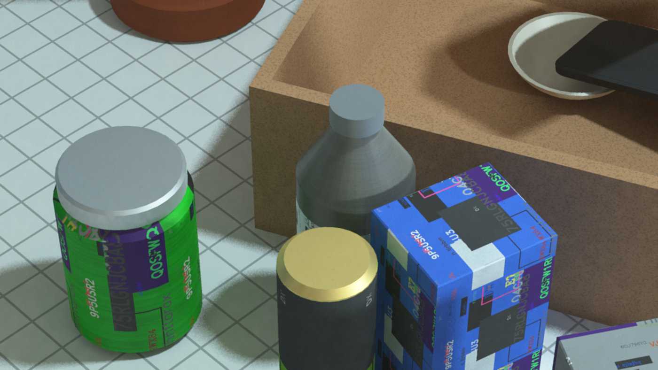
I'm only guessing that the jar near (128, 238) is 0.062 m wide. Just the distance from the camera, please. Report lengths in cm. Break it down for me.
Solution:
Real size ≈ 7.9 cm
Endpoints: (60, 250), (197, 228)
Apparent size = √((197 − 60)² + (250 − 228)²) = 139 px
Focal length ≈ 1680 px
Distance from the camera = focal length × real size ÷ apparent size = 1680 × 7.9 ÷ 139 = 95.5 cm
